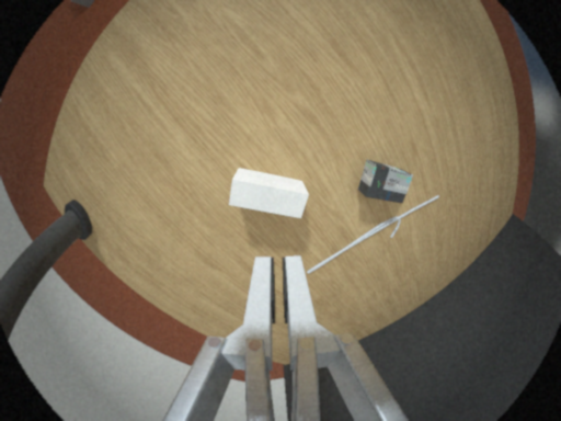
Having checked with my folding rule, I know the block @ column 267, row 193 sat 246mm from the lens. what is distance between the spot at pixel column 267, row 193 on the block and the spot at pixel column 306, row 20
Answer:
276mm.
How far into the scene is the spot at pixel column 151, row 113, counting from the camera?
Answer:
225mm.
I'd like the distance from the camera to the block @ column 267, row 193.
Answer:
246mm.
